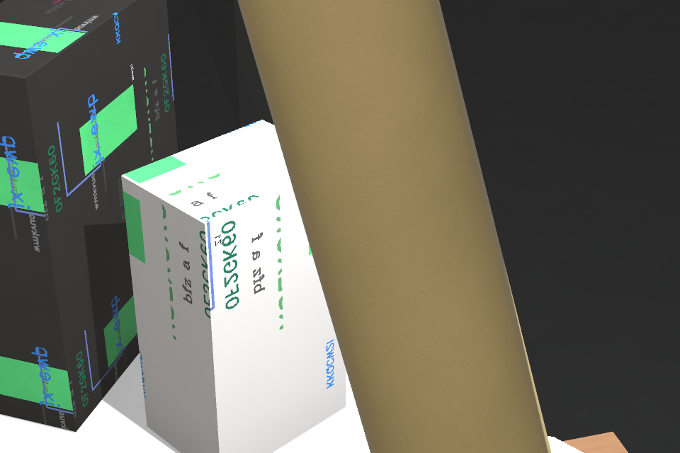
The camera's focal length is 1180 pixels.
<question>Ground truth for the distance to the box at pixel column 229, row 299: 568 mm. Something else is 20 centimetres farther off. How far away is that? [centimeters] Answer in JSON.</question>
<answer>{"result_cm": 76.8}</answer>
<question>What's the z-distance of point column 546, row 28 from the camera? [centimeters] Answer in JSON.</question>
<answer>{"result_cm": 291.3}</answer>
